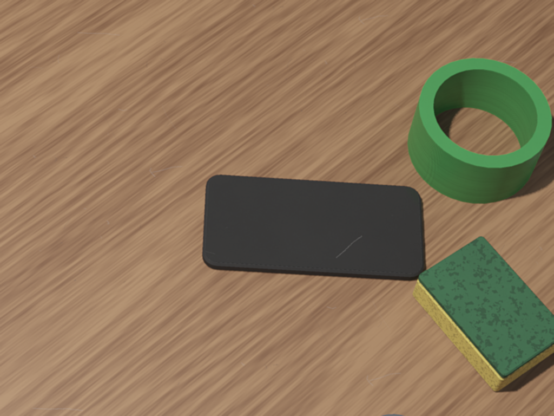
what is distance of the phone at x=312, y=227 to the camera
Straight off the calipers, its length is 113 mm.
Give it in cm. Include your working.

Real span ≈ 11.3 cm, as given
Endpoints: (204, 221), (422, 233)
Apparent span = √((422 - 204)² + (233 - 221)²) = 218 px
Focal length ≈ 1350 px
Depth = focal length × real span / apparent span = 1350 × 11.3 / 218 = 70.0 cm
